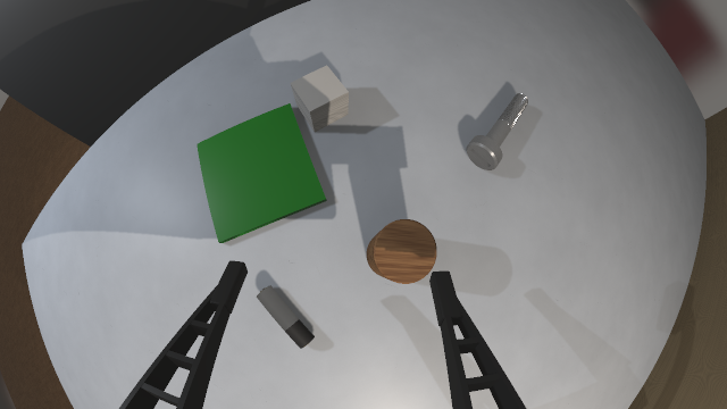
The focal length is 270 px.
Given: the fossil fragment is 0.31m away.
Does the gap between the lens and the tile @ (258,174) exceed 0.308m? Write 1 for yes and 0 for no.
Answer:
0
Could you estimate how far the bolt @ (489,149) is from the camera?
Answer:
~0.189m
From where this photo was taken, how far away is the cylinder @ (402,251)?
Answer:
~0.141m
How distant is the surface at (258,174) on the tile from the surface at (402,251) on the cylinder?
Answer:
~0.128m
